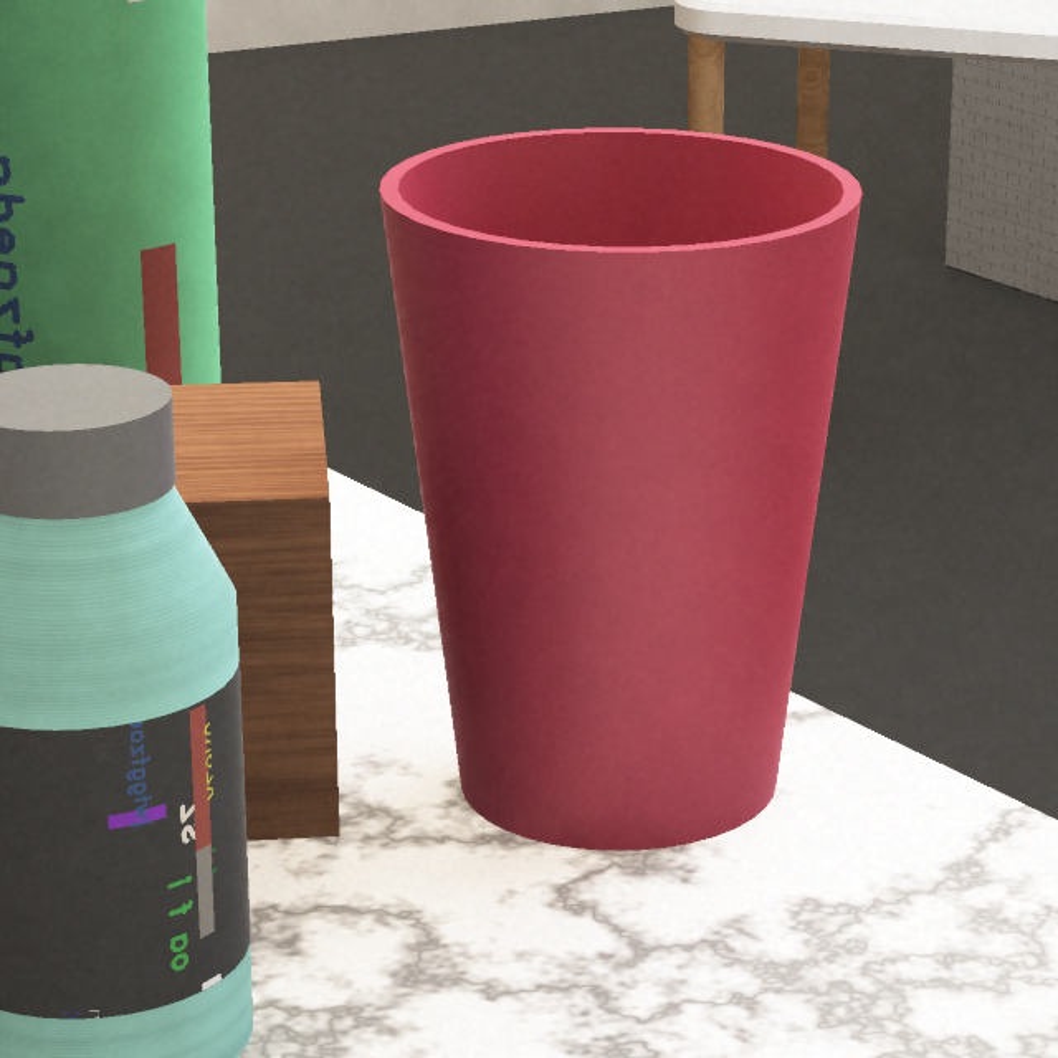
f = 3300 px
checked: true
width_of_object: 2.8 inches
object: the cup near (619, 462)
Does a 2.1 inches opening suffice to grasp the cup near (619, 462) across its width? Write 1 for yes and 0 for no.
0

